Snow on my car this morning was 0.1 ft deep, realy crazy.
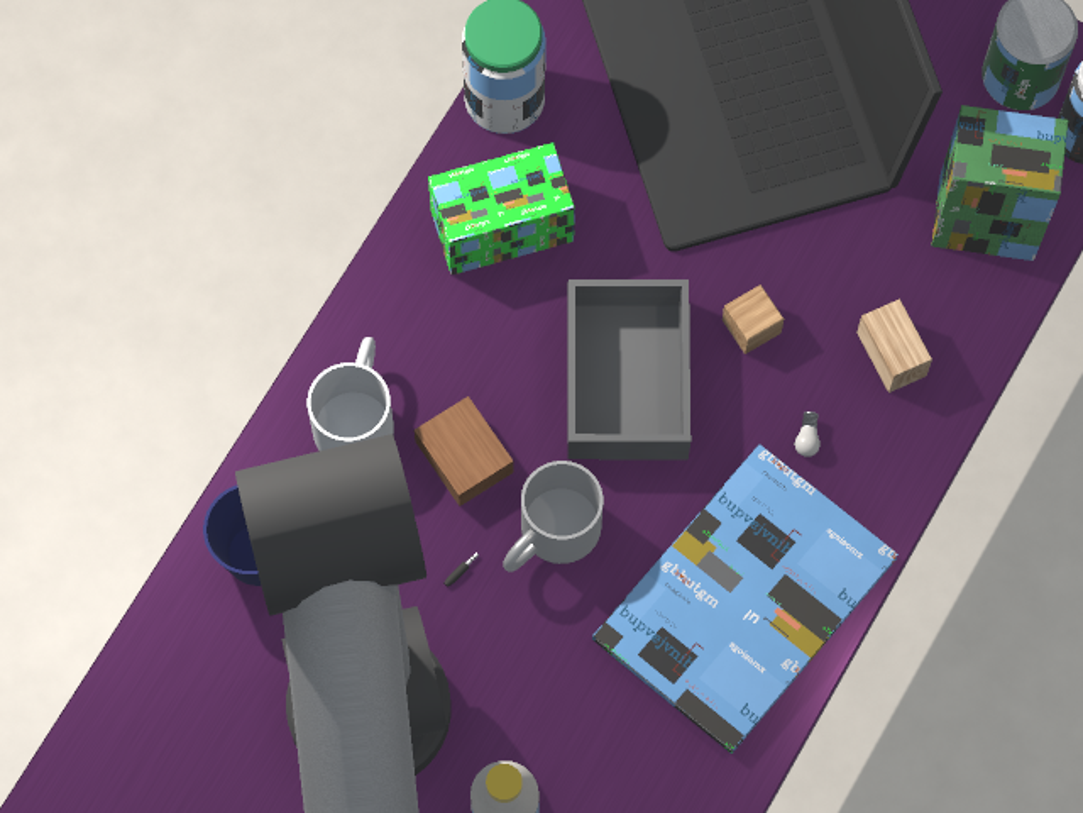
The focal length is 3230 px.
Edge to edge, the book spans 0.5 ft.
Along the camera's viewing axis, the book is 9.4 ft out.
